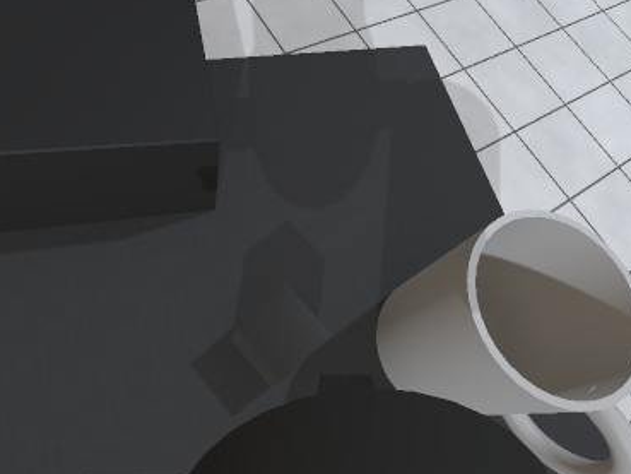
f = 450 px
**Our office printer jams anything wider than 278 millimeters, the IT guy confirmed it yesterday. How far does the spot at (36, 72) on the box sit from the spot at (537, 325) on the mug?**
The distance is about 235 millimeters.

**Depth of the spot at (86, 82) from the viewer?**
The camera is 169 millimeters from the spot at (86, 82).

